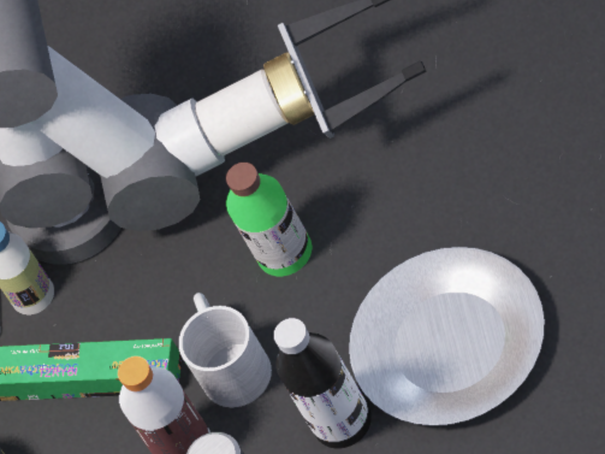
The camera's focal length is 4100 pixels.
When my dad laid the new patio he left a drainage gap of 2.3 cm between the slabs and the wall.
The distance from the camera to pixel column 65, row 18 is 420 cm.
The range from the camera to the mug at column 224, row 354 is 395 cm.
